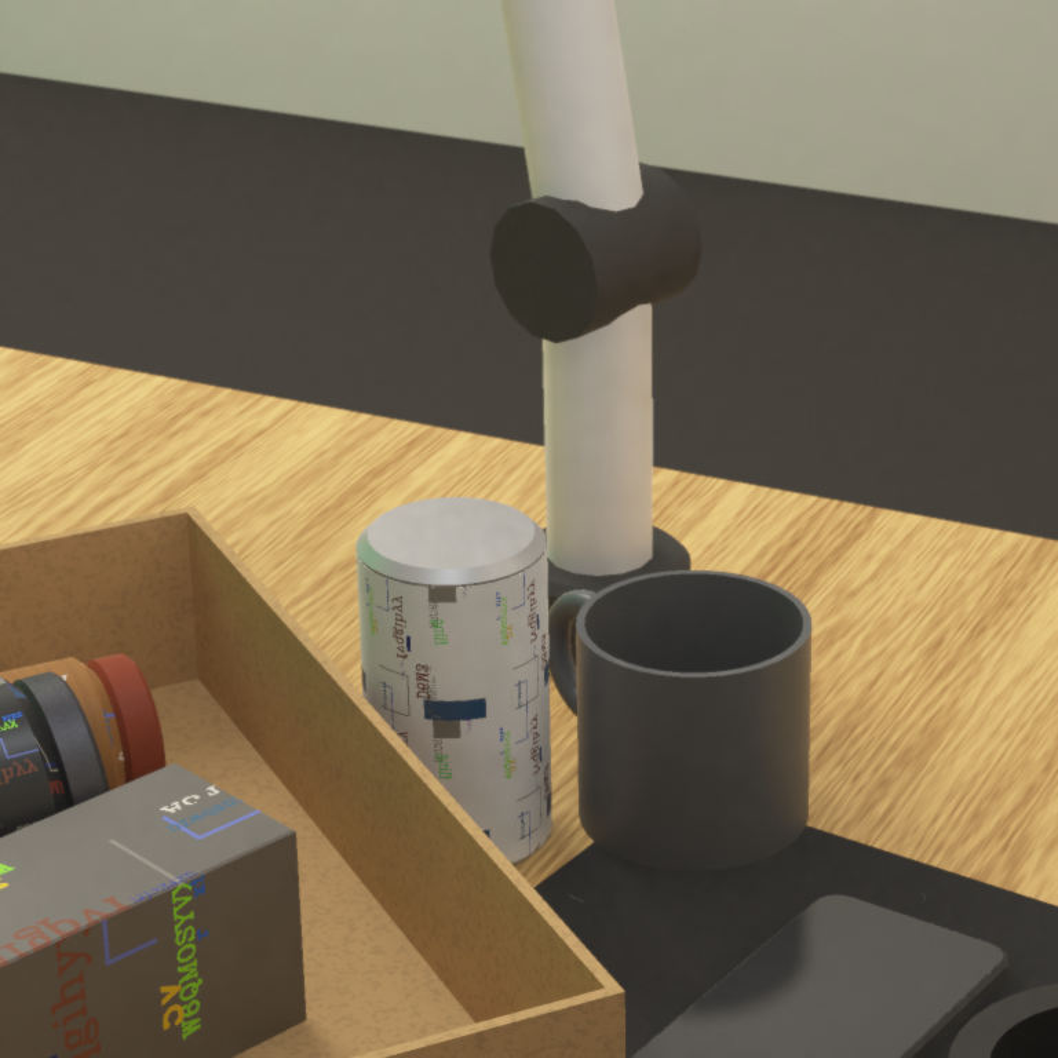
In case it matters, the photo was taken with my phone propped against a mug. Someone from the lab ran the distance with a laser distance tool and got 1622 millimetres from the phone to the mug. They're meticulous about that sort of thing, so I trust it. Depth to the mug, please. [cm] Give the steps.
Distance ≈ 162.2 cm (from the question)
So the depth is 162.2 cm.
